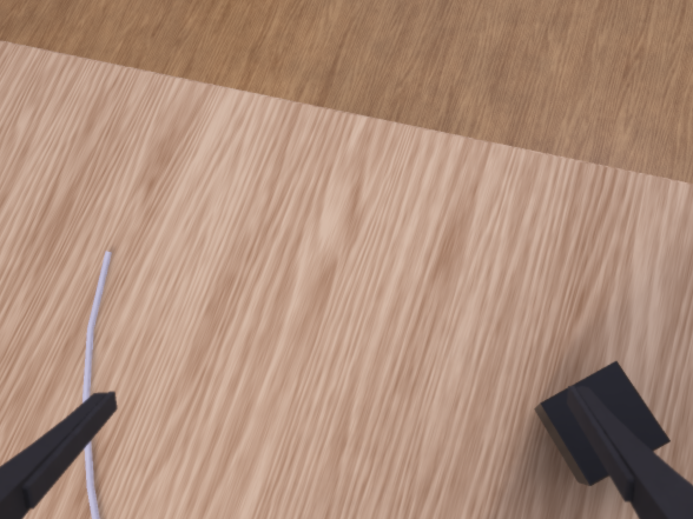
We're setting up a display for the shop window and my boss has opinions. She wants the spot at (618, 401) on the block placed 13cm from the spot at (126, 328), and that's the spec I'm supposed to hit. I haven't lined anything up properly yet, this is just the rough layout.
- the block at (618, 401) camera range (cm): 20.8
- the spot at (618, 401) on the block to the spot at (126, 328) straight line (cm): 22
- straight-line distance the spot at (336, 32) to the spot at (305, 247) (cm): 99.2
